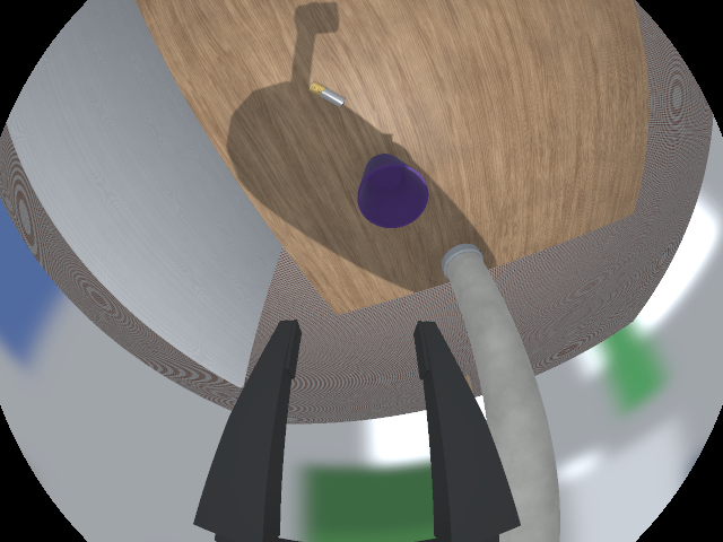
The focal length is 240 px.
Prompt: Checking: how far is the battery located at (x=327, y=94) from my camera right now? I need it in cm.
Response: 25.1 centimeters

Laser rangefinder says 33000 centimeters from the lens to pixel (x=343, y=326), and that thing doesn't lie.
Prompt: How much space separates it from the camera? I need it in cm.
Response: It looks closer to 176.6 centimeters, so I'd double-check that 33000 centimeters.

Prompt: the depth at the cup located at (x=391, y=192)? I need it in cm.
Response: 35.3 centimeters

